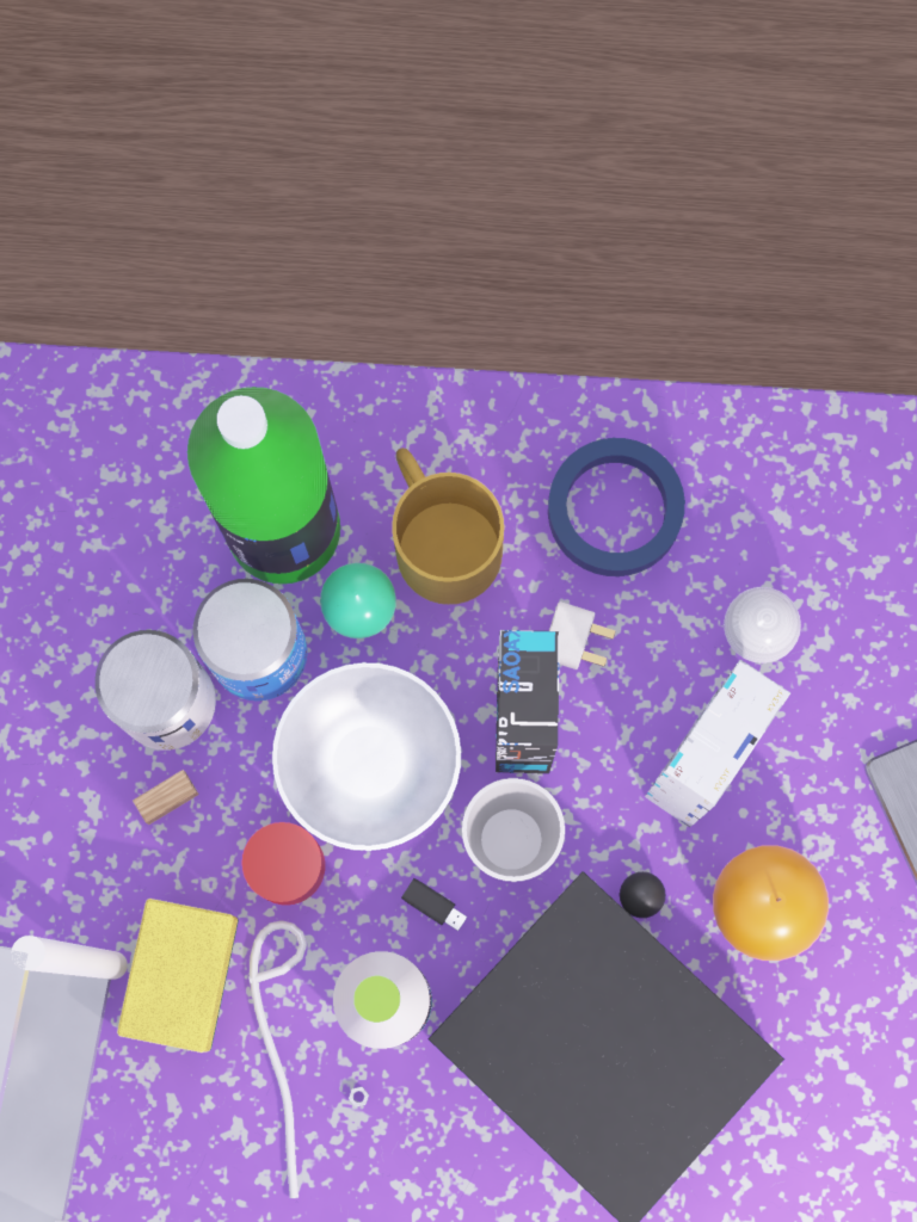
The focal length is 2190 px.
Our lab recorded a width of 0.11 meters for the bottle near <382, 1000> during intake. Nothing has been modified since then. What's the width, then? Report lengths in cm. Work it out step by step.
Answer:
Physical size ≈ 11.0 cm (as stated)
There's nothing to calculate: the width is 11.0 cm.
